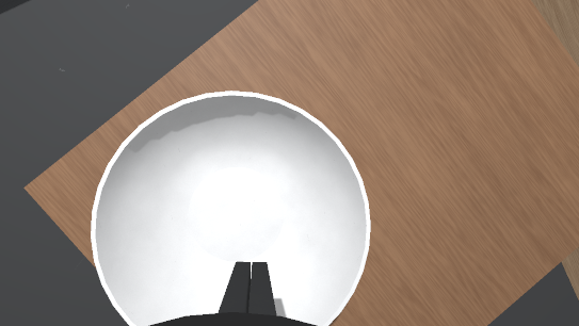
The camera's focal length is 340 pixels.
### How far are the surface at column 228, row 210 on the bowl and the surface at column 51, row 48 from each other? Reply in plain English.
Close to 7.6 inches.

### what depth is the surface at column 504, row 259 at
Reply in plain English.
Roughly 12.6 inches from the viewpoint.

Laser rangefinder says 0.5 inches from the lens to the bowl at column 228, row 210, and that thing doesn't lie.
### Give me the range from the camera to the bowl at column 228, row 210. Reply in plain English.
It looks closer to 11 inches, so I'd double-check that 0.5 inches.

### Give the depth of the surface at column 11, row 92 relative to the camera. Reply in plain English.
I'd say 10.1 inches.

